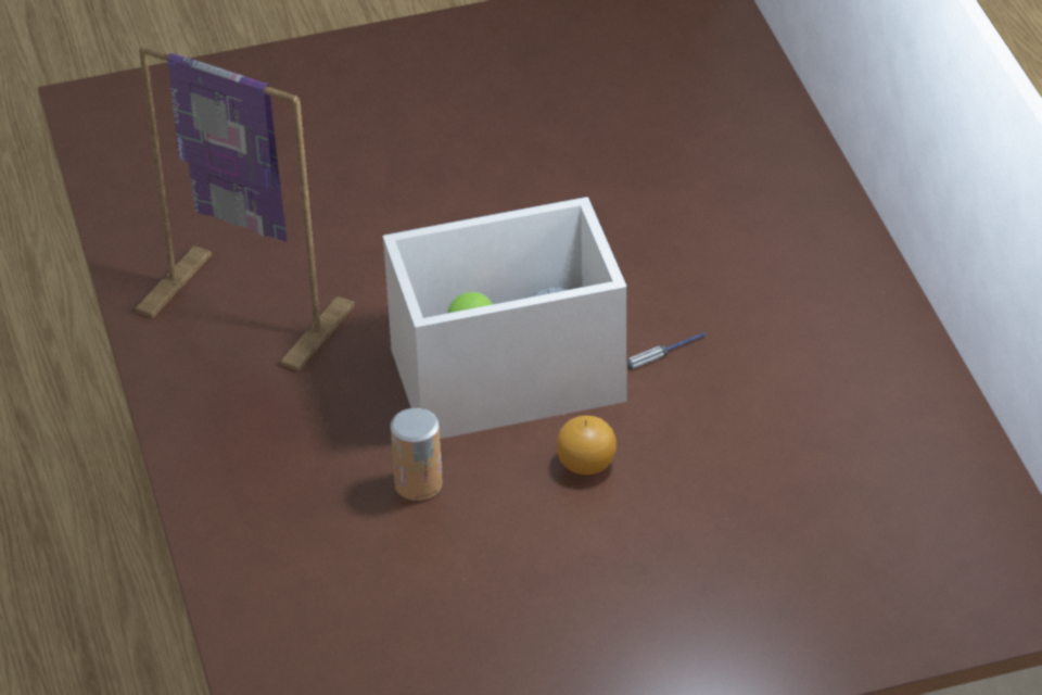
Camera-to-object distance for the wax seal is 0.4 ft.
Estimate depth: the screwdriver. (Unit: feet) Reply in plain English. Relative to the camera, the screwdriver sits at a depth of 15 ft.
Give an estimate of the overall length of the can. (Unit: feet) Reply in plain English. The overall length of the can works out to 0.4 ft.
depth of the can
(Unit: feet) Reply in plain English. Measured from the camera, the can is 14.1 ft away.
